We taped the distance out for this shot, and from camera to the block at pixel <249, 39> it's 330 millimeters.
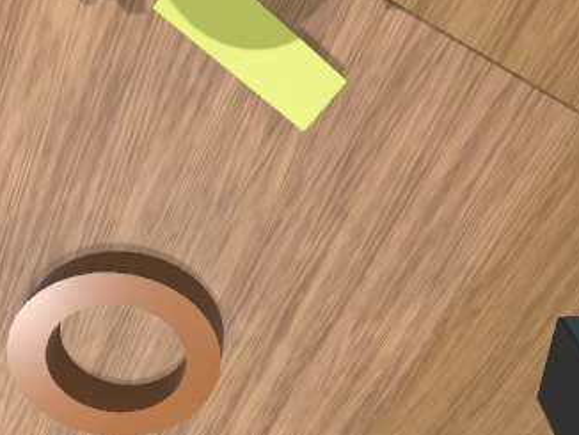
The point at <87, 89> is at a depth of 362 millimeters.
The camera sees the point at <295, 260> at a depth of 419 millimeters.
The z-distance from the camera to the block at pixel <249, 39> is 330 millimeters.
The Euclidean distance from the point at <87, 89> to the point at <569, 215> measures 1498 millimeters.
